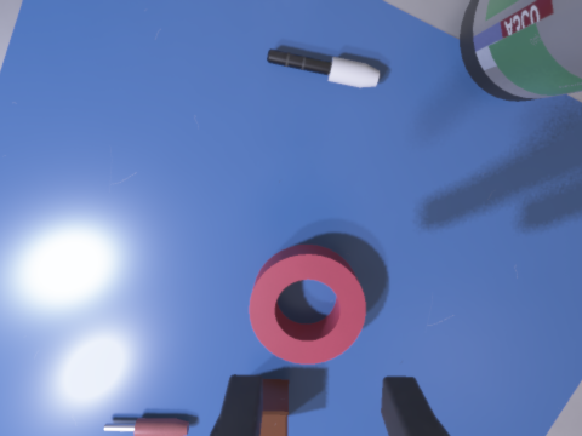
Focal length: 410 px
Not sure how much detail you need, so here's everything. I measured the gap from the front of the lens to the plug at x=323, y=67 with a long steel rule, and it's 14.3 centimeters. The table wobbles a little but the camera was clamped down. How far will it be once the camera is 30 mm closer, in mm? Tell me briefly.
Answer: That would be 113 mm.
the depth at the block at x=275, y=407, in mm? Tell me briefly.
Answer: Depth: 153 mm.
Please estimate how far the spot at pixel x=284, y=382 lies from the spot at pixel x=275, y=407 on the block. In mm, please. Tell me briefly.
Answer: It comes to 17 mm.
